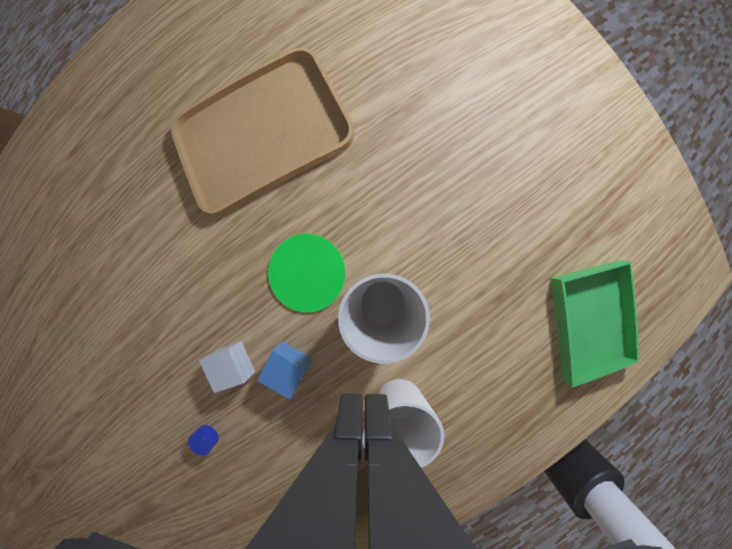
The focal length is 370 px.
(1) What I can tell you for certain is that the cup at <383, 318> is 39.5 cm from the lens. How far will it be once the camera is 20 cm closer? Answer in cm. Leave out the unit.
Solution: 19.5
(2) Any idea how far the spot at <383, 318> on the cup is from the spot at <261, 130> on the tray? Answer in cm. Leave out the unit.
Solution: 25.3
